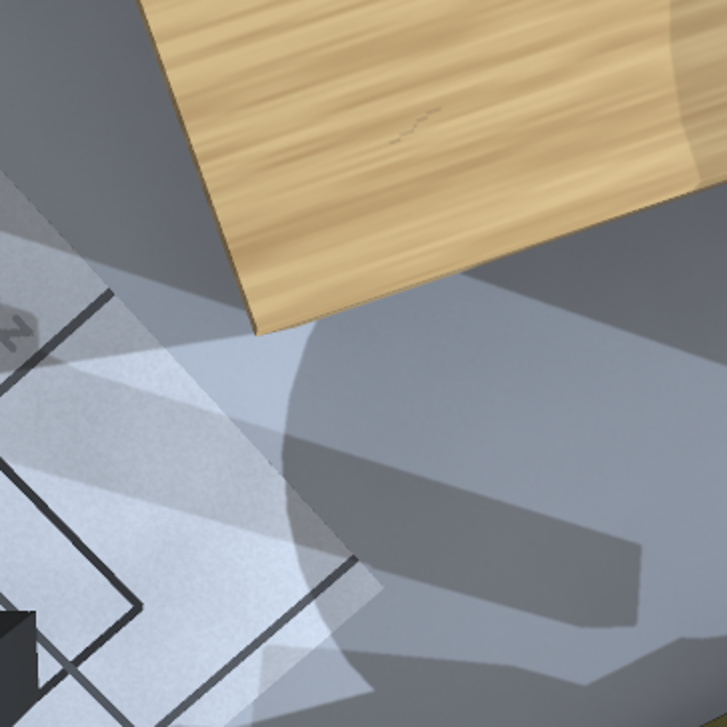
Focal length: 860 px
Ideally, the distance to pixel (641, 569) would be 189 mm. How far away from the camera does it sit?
Roughly 130 mm from the viewpoint.
